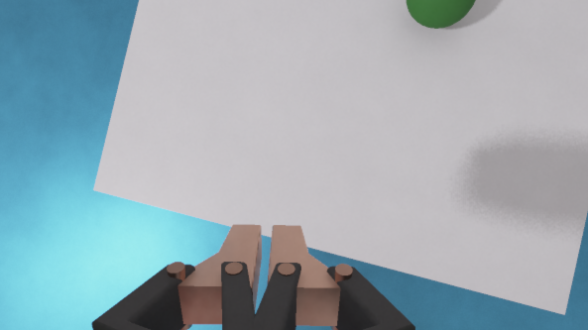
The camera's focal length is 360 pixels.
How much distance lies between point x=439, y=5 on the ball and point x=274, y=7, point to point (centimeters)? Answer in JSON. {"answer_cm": 11.7}
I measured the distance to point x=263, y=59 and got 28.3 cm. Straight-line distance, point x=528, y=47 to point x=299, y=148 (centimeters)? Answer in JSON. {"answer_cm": 17.8}
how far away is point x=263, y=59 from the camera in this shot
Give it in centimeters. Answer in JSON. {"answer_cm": 28.3}
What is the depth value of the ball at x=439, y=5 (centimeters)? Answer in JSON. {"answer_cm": 22.7}
